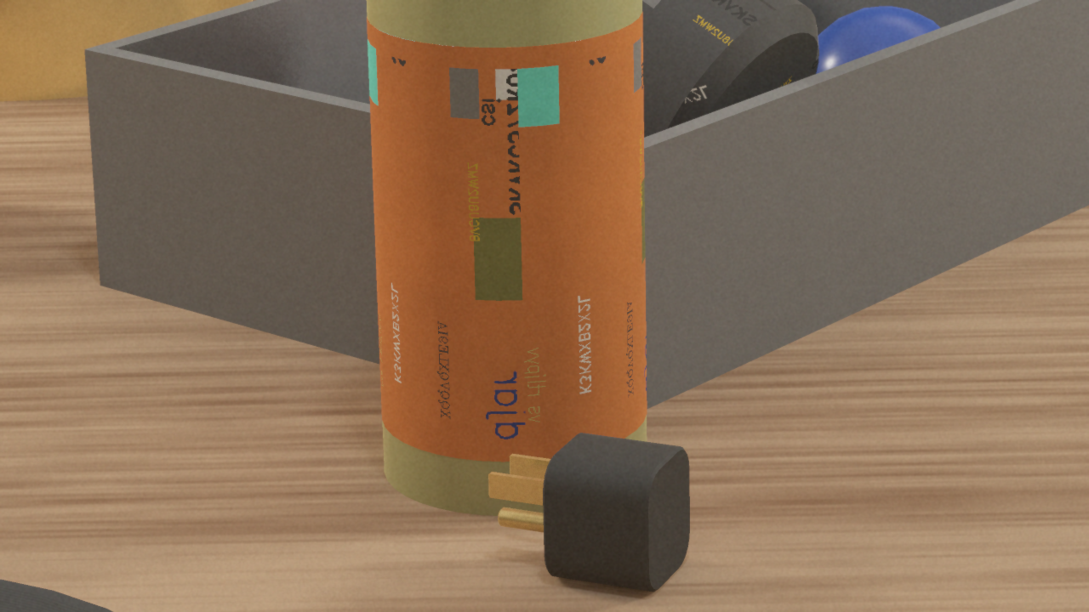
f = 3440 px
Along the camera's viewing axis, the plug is 0.82 metres out.
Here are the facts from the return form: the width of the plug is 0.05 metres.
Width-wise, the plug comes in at 0.05 metres.
